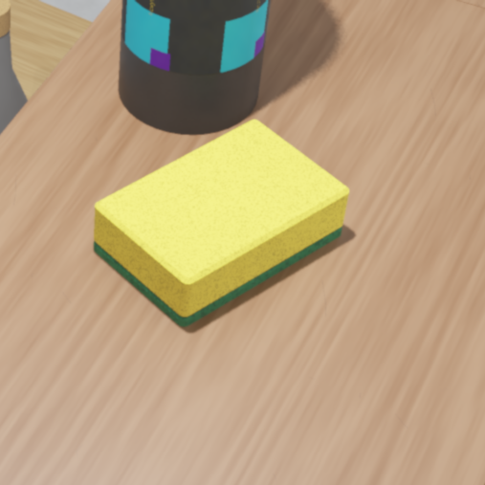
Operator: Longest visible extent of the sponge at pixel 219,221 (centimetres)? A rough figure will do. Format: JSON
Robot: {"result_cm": 11}
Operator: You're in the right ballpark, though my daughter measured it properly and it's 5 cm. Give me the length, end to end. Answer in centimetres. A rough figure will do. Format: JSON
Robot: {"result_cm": 5}
